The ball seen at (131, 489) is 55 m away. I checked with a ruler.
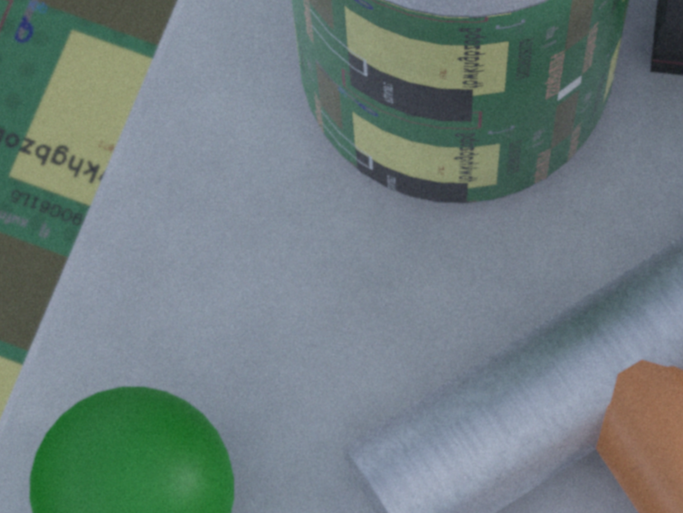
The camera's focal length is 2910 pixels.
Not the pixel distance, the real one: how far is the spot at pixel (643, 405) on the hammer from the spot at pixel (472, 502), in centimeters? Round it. 4 cm
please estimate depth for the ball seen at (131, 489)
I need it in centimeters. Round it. It looks closer to 55 cm, so I'd double-check that 55 m.
